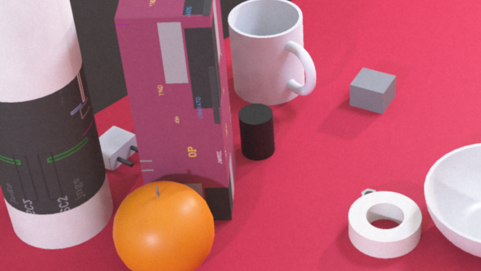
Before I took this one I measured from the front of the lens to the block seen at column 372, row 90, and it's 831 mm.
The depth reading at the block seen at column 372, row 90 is 831 mm.
